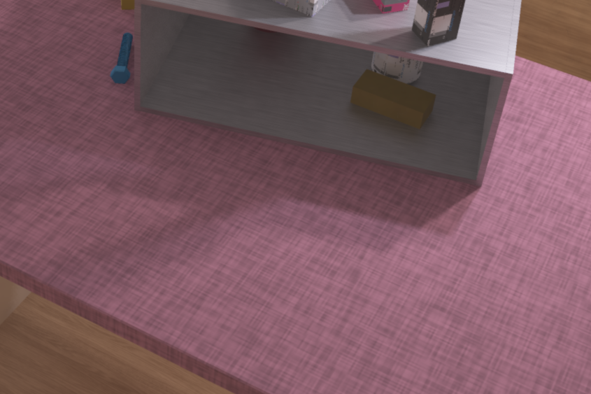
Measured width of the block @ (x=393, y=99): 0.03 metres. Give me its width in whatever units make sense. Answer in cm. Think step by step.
True size: about 3.0 cm (given)
There's nothing to calculate: the width is 3.0 cm.
